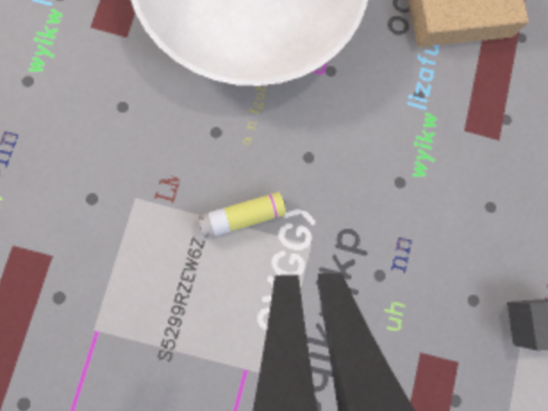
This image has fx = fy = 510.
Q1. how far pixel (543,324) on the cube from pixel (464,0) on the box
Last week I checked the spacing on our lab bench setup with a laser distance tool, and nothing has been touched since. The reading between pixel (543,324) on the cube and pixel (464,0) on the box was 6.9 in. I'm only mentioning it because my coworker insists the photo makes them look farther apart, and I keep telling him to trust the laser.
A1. 6.9 in.

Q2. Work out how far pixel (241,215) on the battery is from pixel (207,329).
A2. ~2.4 in.

